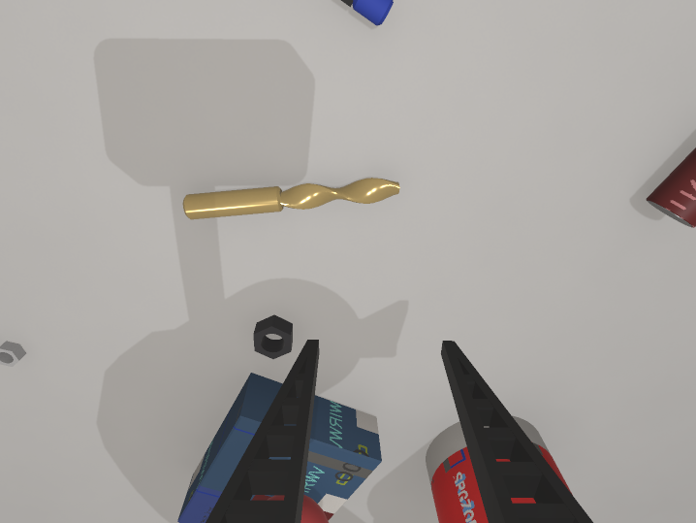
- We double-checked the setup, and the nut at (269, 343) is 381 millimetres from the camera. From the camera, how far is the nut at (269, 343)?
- The nut at (269, 343) is at a depth of 381 millimetres.
